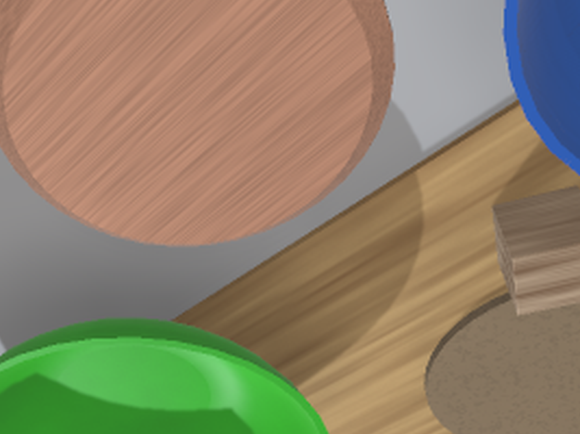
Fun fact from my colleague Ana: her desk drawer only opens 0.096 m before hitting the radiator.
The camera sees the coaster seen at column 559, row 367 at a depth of 0.384 m.
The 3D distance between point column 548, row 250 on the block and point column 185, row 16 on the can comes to 0.197 m.
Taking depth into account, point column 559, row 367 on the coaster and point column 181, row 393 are 0.145 m apart.
